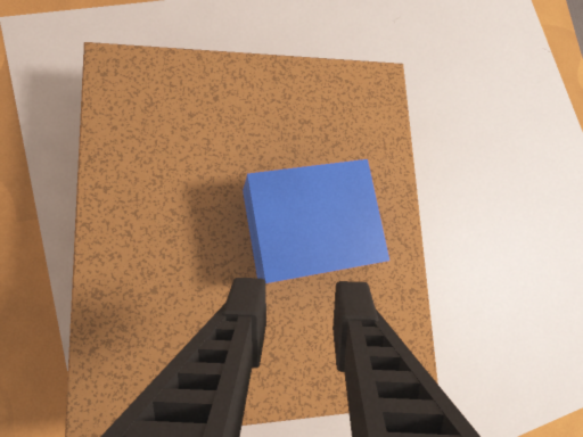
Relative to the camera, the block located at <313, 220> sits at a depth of 5 inches.
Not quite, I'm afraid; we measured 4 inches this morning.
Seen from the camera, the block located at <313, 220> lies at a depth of 4 inches.
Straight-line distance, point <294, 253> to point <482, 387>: 4 inches.
